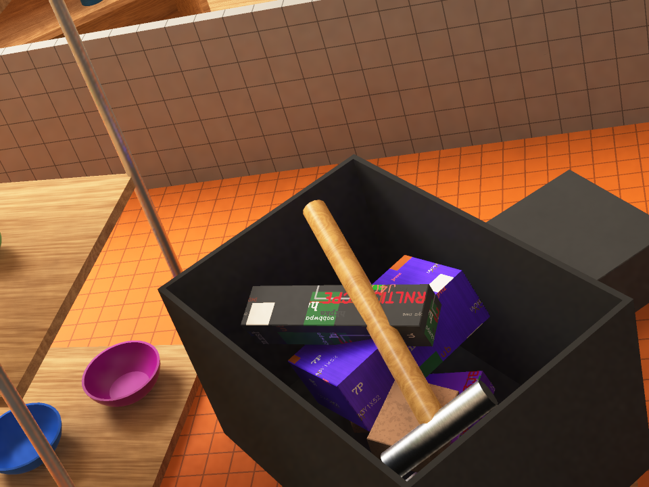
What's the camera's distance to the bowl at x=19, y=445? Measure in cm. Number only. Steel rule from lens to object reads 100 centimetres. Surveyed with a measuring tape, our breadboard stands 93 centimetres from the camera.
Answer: 100
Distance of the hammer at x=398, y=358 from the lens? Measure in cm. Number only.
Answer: 78.6
